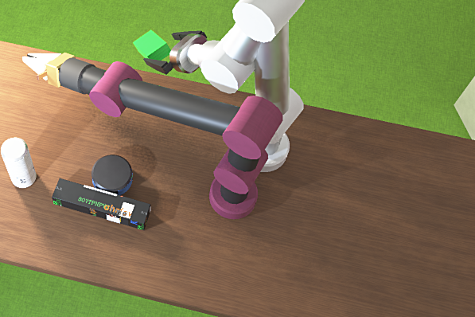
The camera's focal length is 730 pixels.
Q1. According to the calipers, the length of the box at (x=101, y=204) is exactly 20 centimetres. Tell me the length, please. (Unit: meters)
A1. 0.2

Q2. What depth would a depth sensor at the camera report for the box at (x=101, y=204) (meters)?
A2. 1.48

